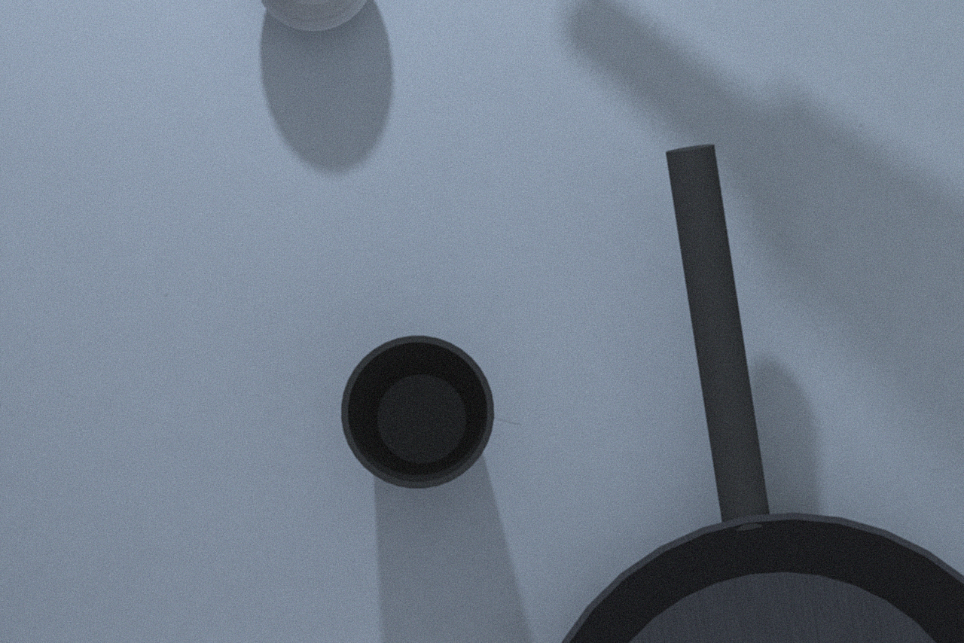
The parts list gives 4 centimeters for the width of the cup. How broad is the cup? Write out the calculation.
Real span = 4.0 cm (given)
There's nothing to calculate: the width is 4.0 cm.
